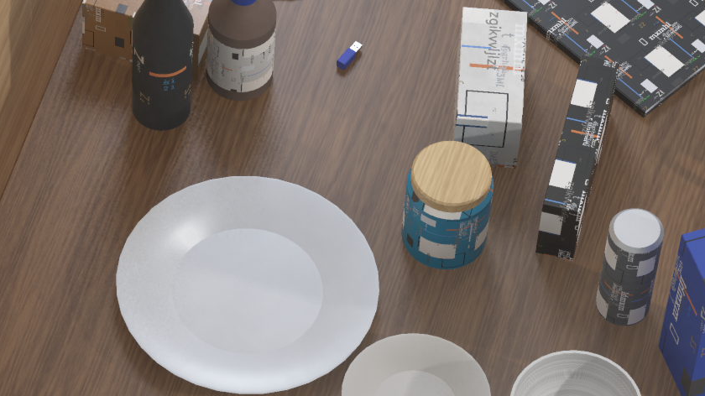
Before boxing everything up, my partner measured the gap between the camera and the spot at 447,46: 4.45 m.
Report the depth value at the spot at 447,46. 4.45 m
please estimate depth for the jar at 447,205 4.19 m
